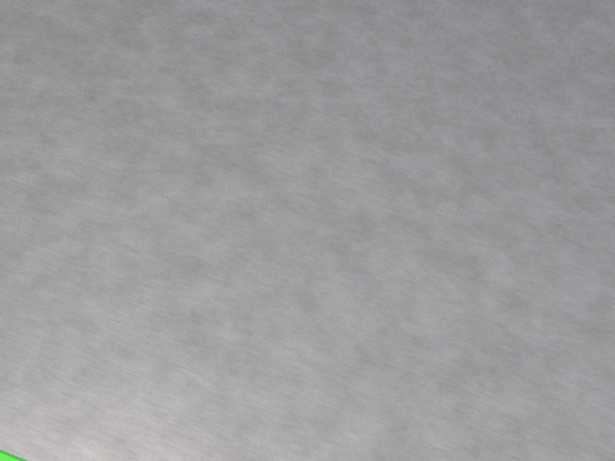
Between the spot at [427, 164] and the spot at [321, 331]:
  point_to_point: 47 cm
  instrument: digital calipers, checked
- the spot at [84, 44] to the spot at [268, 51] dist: 41.3 cm.
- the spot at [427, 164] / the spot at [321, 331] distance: 47 cm.
